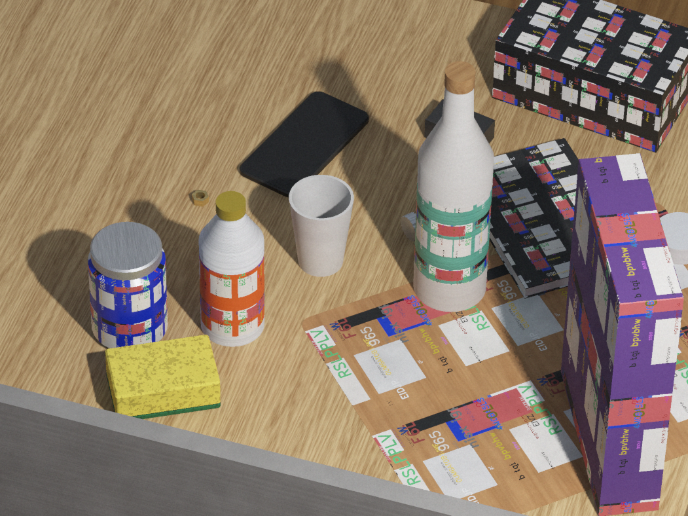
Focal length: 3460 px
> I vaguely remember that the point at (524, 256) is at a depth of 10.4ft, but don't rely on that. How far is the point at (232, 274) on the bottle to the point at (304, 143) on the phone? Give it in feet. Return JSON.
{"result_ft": 1}
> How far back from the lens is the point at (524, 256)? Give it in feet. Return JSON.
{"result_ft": 11.9}
